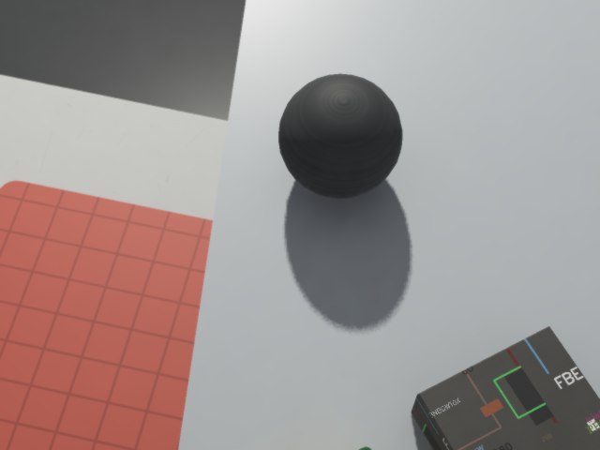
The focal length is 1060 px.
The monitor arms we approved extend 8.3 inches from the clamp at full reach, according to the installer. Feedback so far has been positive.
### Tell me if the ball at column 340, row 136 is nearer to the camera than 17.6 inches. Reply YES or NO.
NO

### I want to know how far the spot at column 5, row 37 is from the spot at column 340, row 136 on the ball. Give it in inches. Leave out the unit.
56.6

